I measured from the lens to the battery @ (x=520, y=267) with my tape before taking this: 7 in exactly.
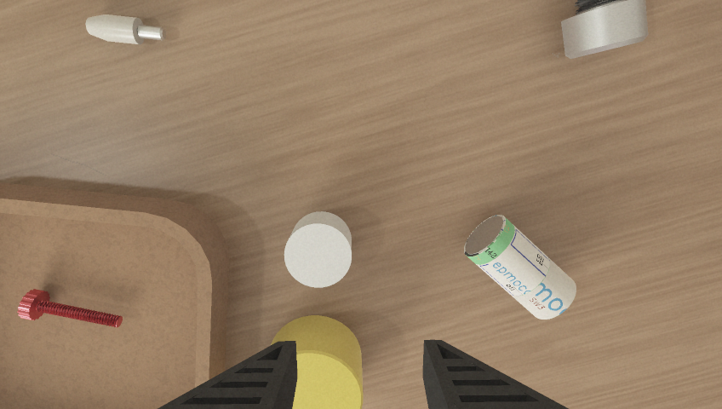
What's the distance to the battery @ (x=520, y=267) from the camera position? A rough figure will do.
That's 7 in.
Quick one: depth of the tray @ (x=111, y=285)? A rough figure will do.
It's 8 in away.
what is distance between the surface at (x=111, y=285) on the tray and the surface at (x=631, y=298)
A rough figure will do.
10 in
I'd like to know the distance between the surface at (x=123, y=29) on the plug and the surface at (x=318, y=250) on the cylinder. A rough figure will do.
It comes to 5 in.
